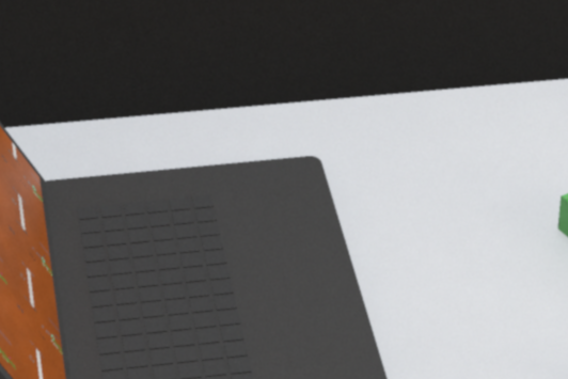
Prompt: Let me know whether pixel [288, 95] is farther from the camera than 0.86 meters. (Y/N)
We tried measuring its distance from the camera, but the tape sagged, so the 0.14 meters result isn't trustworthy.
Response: Y

